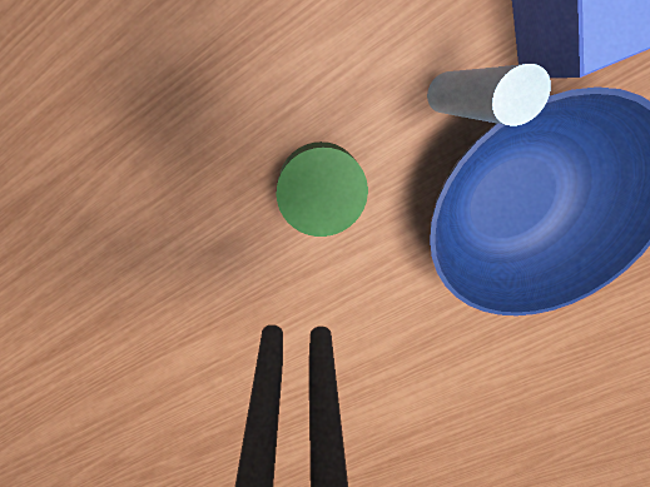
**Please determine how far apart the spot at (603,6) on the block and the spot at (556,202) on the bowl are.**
About 122 mm.

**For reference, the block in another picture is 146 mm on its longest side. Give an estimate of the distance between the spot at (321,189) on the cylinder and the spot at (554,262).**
My estimate is 177 mm.

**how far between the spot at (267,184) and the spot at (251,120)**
About 42 mm.

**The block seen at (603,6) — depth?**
155 mm, roughly.

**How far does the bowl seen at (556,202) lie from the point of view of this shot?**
Roughly 243 mm from the viewpoint.

